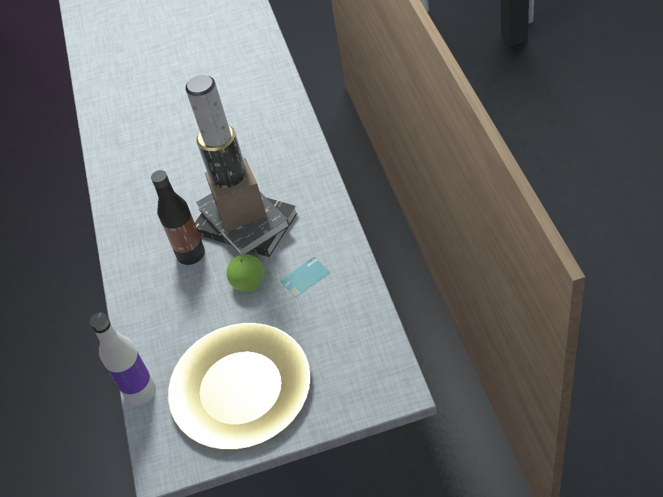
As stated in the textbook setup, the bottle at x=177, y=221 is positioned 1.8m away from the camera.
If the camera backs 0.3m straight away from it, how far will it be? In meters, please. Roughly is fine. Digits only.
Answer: 2.1
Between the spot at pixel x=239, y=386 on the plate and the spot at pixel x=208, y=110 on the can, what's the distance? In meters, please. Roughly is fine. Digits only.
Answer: 0.5
